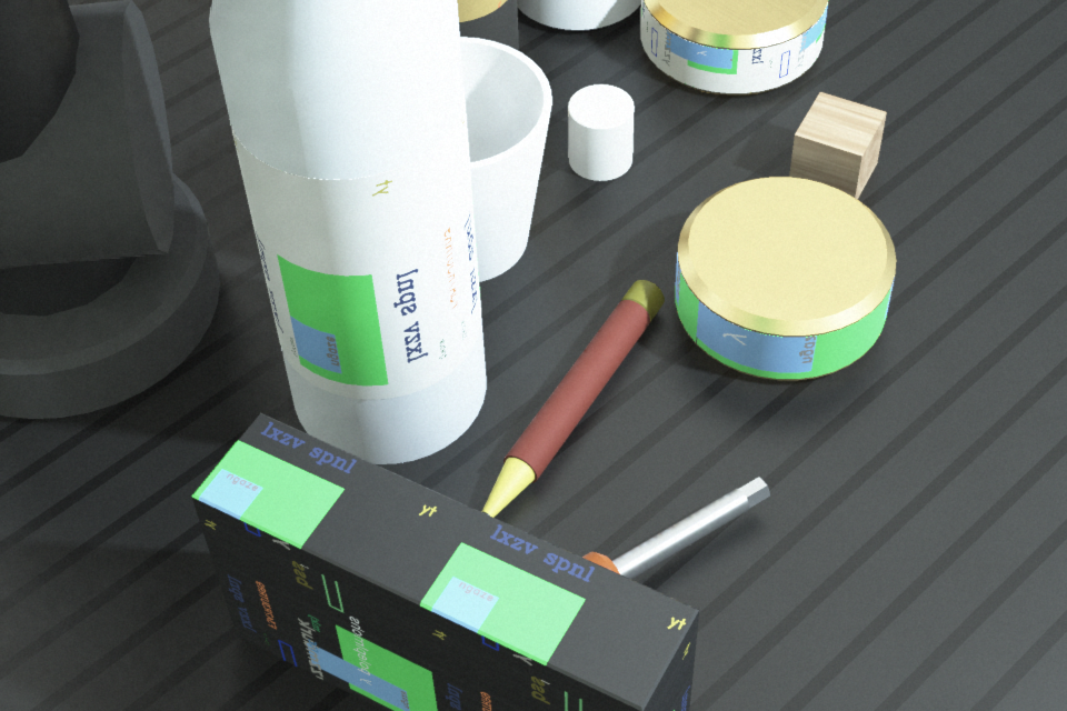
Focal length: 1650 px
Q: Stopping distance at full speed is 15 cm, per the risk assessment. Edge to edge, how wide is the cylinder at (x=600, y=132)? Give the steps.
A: Depth: about 70.3 cm
Edge pixels: (568, 132), (632, 132)
Span in the image = 632 - 568 = 64 px
Actual span = depth * span in the image / focal length = 70.3 * 64 / 1650 = 2.7 cm
